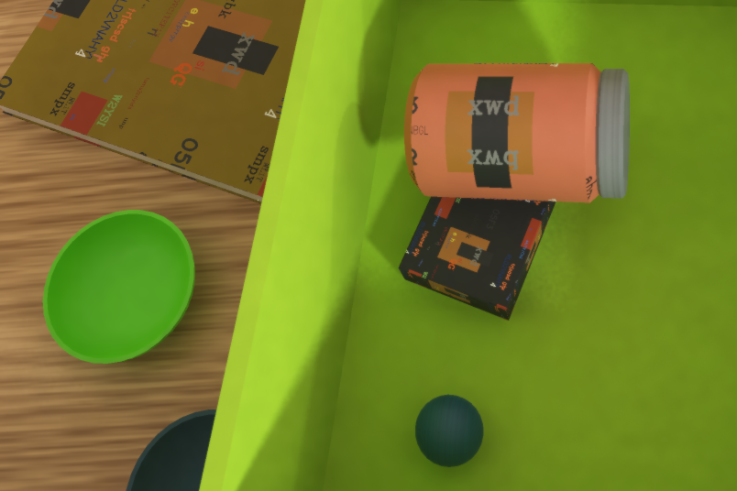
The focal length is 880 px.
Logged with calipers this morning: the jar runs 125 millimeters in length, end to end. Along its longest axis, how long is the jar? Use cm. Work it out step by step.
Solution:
Actual size = 12.5 cm (your figure)
So the length is 12.5 cm.
